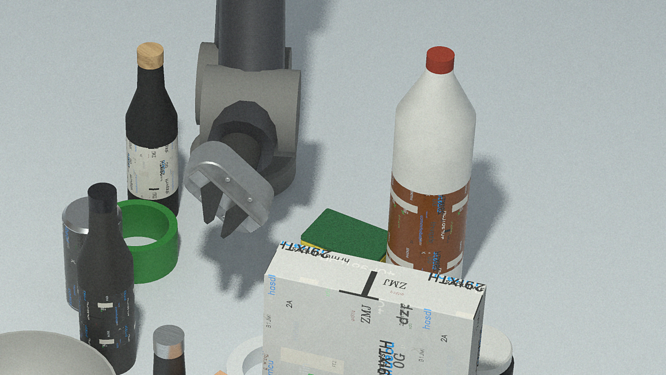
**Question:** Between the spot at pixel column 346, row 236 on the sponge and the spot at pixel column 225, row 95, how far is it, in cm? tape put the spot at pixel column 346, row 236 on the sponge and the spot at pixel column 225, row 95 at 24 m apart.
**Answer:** That 24 m doesn't fit this picture. I'd estimate 24cm.

